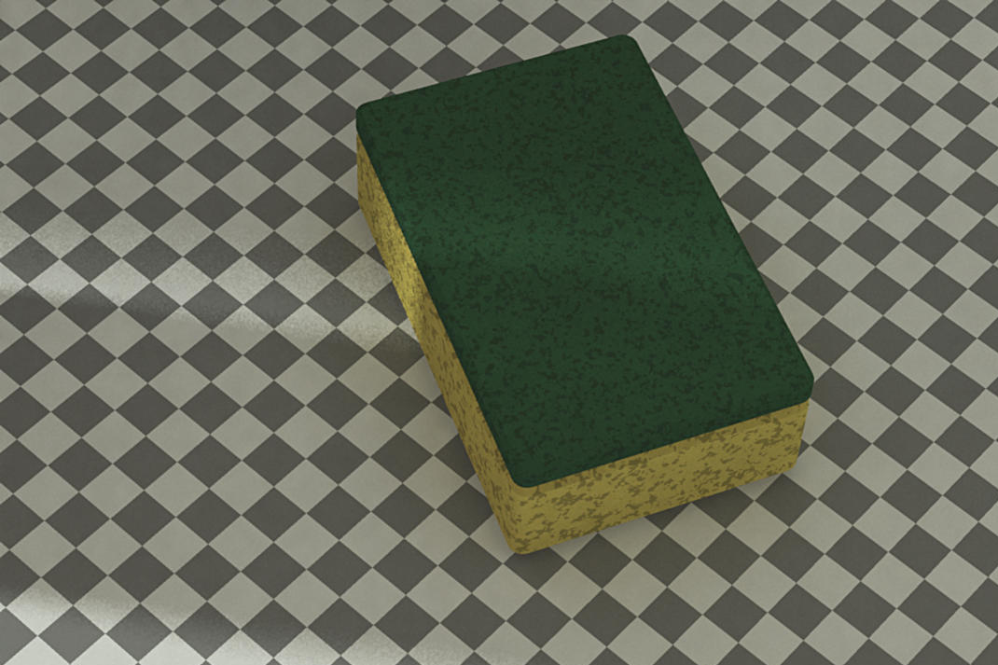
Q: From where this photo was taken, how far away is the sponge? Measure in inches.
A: 18.6 inches.
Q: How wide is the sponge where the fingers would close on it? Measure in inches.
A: 2.4 inches.
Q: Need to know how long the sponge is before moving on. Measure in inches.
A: 3.5 inches.
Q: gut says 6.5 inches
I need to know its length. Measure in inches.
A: 3.5 inches.
